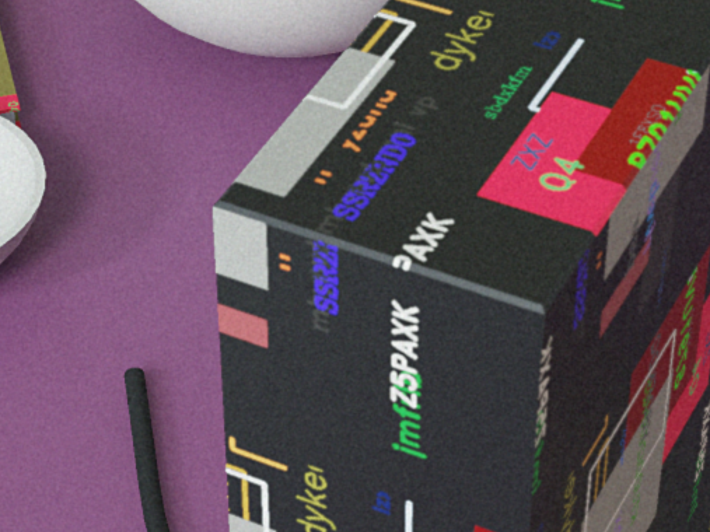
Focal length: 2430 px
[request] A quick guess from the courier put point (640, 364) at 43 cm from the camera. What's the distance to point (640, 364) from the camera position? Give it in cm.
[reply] Somewhere near 40 cm.
